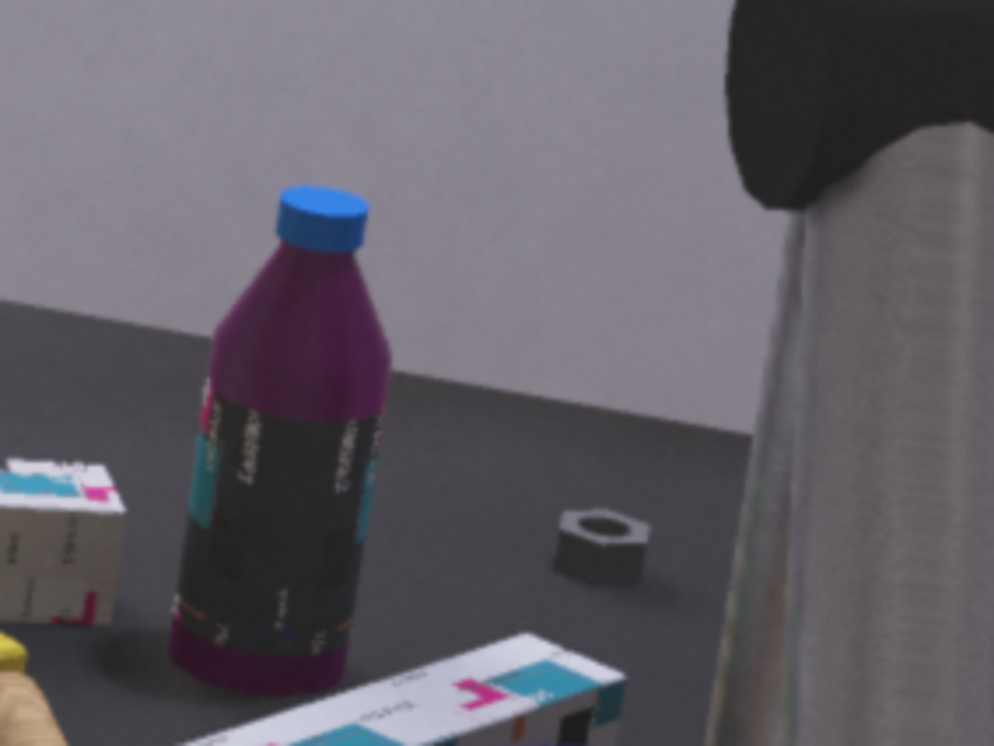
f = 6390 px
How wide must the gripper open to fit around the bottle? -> 0.06 m
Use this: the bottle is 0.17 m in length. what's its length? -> 0.17 m
